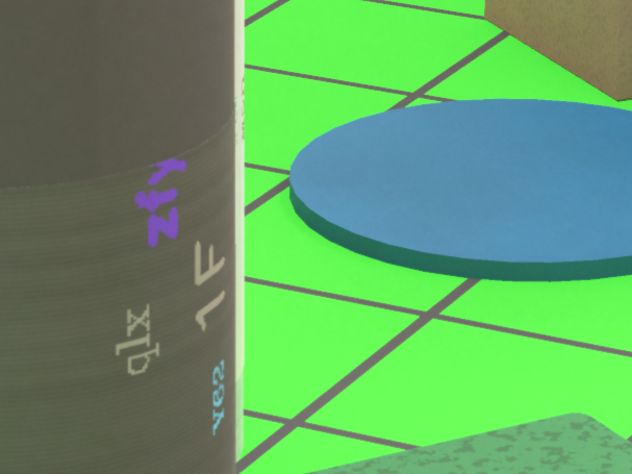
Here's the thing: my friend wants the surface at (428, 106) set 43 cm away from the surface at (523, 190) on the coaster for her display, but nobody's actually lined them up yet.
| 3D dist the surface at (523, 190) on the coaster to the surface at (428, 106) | 5.2 cm |
